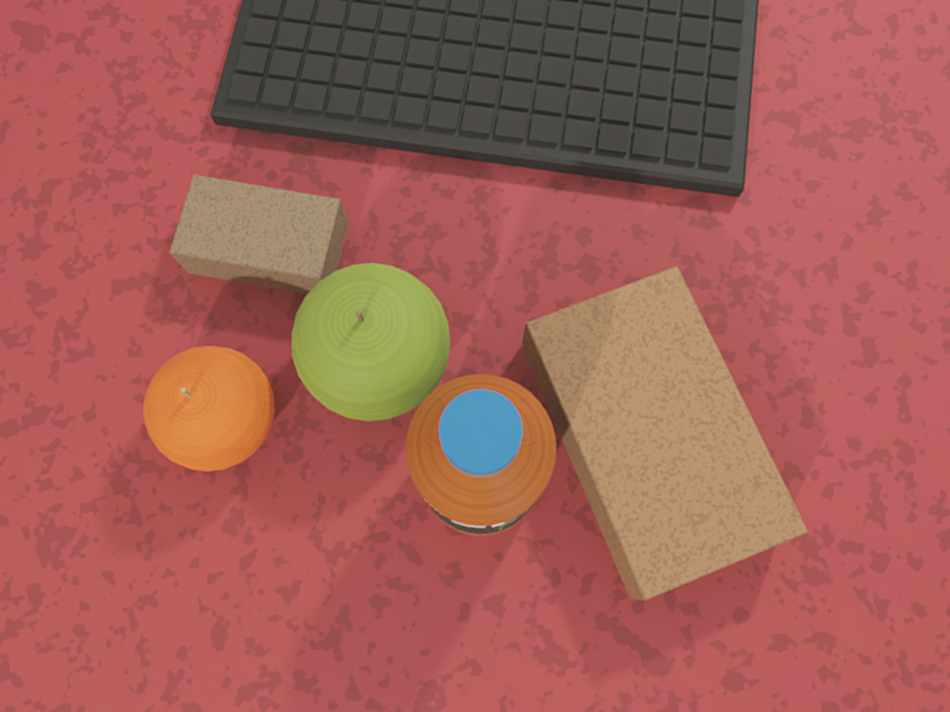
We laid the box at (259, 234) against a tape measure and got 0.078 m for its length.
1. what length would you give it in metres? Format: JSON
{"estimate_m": 0.078}
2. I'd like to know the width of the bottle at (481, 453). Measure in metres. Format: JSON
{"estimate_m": 0.056}
